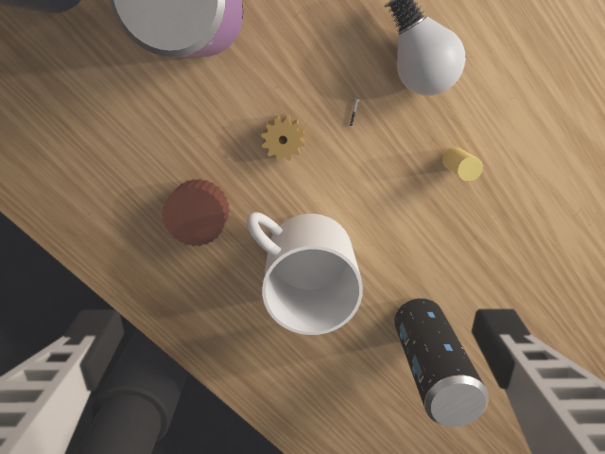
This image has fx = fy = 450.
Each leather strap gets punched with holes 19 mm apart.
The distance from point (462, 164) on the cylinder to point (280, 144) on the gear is 160 mm.
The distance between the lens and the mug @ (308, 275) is 472 mm.
